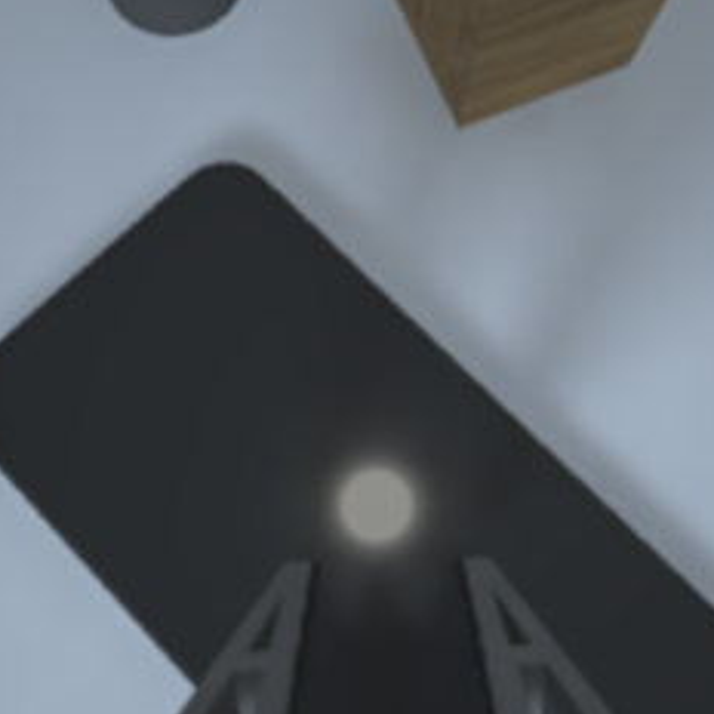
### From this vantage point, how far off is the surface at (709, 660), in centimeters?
~10.4 cm

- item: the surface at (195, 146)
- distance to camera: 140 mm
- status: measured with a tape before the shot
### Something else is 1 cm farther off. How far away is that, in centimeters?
15 cm

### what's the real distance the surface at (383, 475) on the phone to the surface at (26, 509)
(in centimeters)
~6.9 cm

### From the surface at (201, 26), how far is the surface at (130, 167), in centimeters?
~3.6 cm

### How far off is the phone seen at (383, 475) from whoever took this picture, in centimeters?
~11.4 cm

